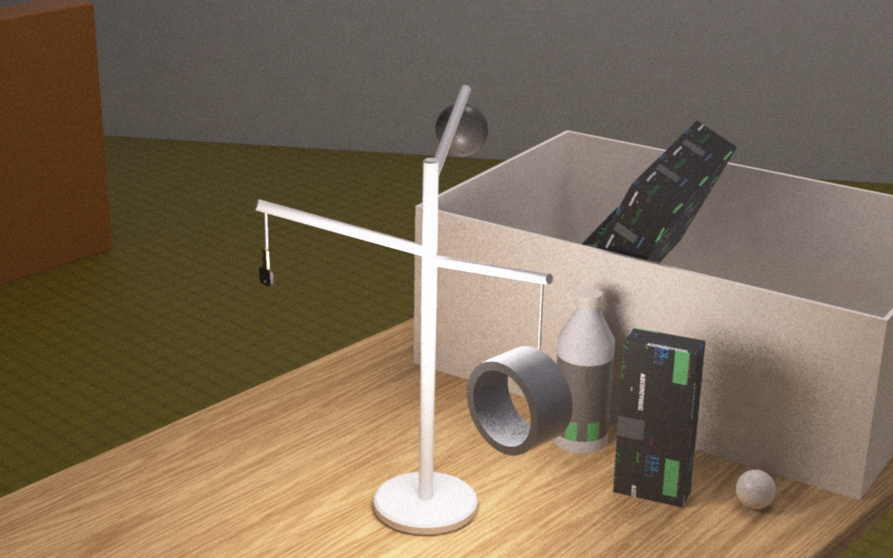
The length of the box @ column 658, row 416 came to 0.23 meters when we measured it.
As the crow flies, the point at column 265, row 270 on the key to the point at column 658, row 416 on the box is 0.54 meters.
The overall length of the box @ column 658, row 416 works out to 0.23 meters.
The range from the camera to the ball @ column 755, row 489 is 1.87 meters.
